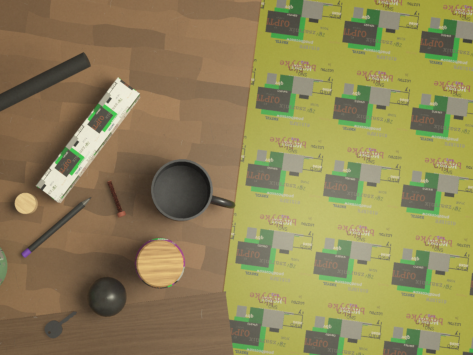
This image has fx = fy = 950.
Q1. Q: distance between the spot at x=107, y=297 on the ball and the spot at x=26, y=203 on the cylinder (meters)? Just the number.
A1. 0.18

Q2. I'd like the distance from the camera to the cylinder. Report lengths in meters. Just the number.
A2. 1.38

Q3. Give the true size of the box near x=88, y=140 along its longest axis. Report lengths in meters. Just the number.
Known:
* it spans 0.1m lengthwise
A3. 0.1

